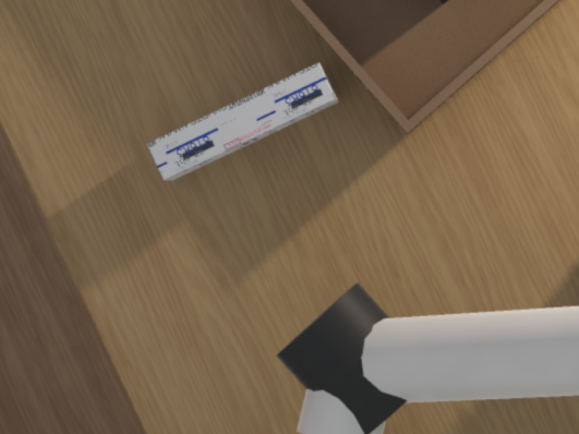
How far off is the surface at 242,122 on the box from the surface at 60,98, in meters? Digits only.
0.2
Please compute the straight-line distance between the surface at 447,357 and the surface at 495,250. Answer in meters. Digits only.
0.29
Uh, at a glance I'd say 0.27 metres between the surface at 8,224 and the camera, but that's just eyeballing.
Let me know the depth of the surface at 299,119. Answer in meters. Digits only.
2.4
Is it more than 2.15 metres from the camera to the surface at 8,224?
Yes
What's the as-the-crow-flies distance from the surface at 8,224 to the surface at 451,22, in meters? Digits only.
0.92
